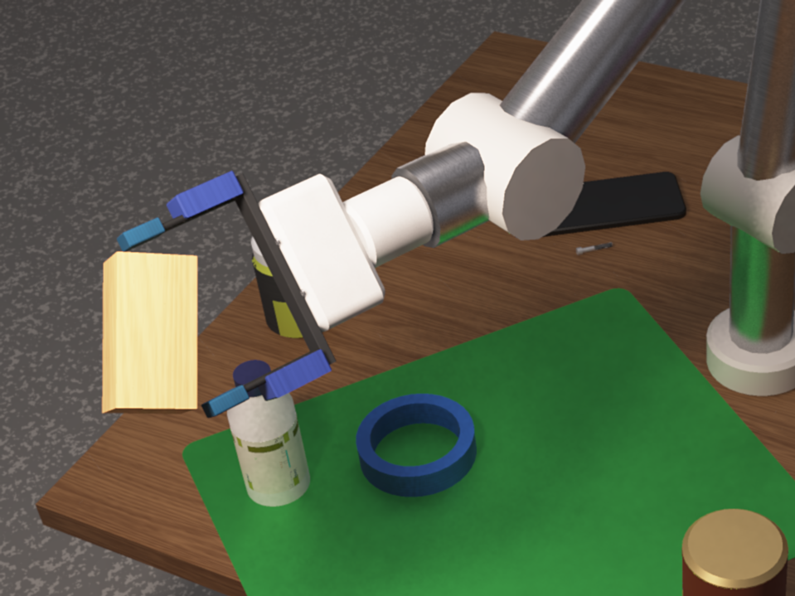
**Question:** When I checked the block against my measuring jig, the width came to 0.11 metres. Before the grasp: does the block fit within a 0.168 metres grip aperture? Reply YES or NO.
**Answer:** YES.

